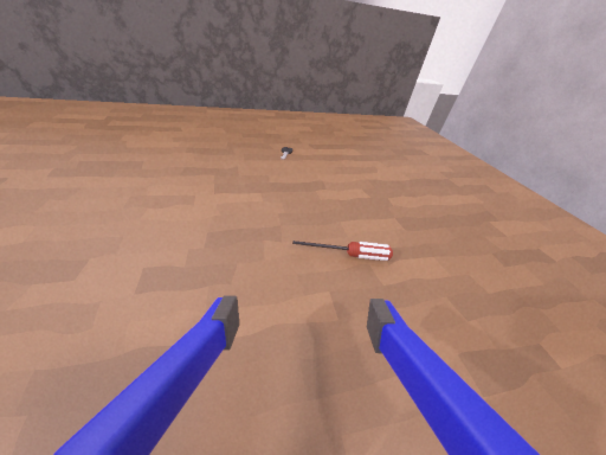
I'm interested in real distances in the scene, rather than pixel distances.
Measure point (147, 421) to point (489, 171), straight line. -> Around 55.1 cm.
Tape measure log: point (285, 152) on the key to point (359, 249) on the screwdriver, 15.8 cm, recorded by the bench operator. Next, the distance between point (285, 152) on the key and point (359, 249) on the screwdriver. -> Straight line: 15.8 cm.
